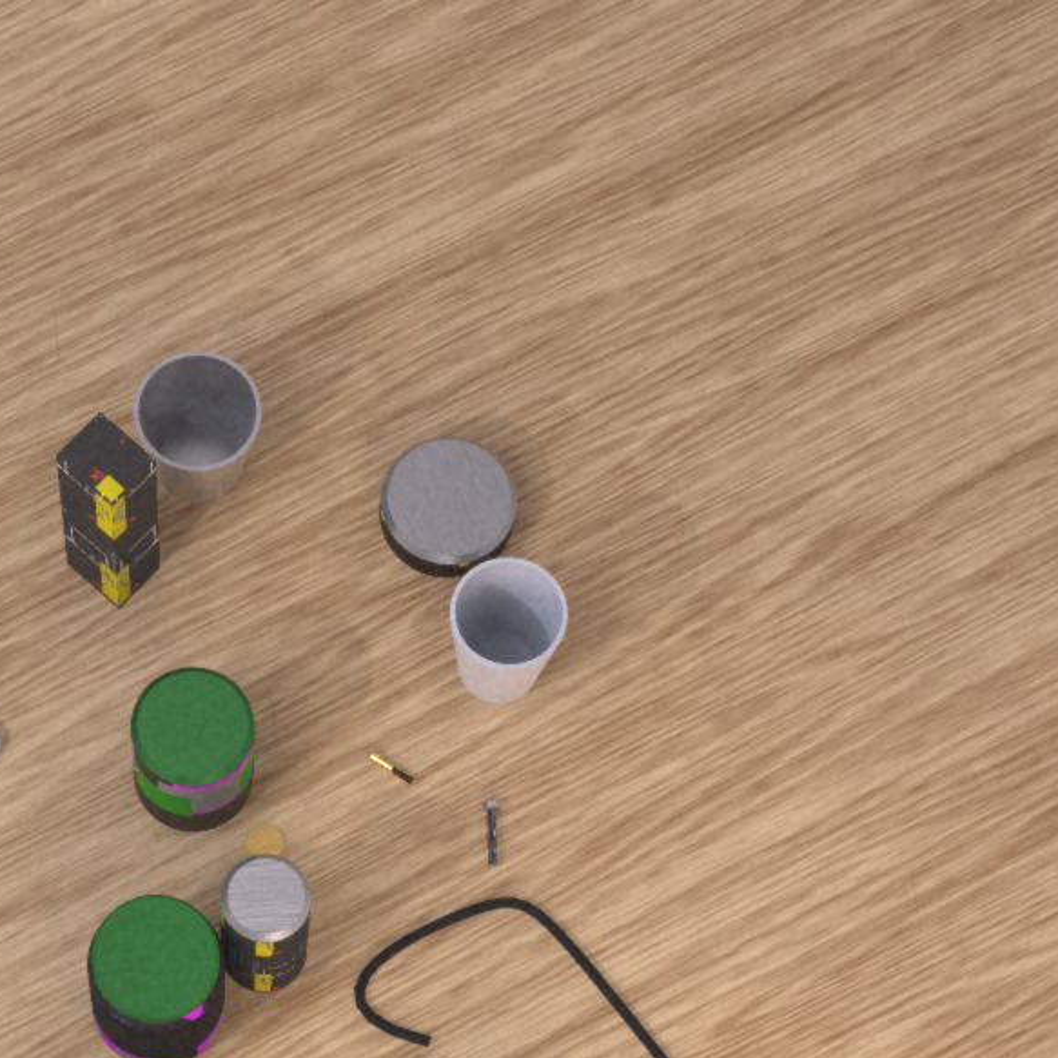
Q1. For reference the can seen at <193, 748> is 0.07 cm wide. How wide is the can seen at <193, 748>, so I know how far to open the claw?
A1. It looks closer to 0.07 m, so I'd double-check that 0.07 cm.

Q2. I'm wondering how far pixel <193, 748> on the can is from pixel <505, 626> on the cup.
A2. 0.24 m

